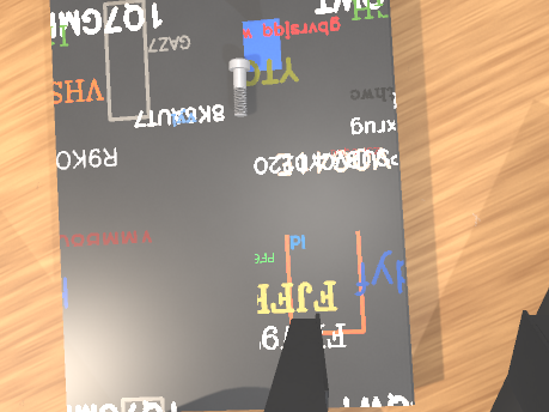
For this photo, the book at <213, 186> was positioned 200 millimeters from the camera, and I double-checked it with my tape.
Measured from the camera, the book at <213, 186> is 200 millimeters away.
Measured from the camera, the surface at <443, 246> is 206 millimeters away.
